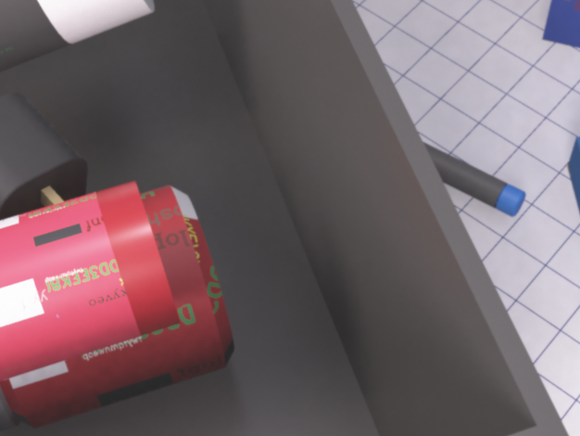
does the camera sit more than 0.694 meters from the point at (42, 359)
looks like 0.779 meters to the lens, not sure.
no
